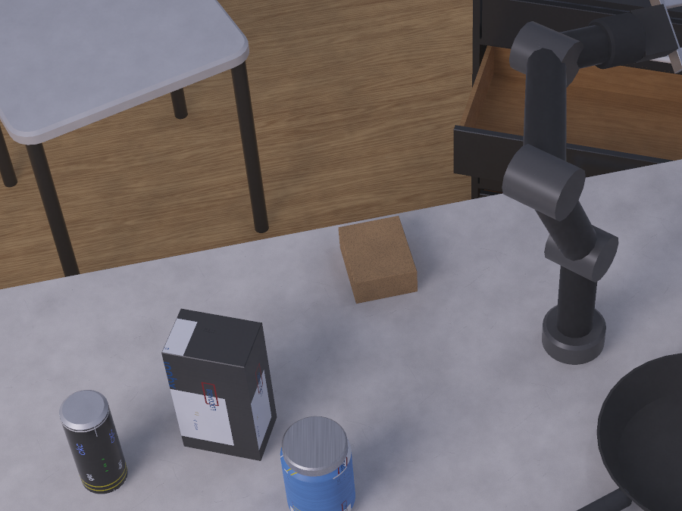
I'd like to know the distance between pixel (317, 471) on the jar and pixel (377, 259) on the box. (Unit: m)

approx 0.37 meters

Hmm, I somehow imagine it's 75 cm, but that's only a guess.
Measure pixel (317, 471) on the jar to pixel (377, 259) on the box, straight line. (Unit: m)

~0.37 meters

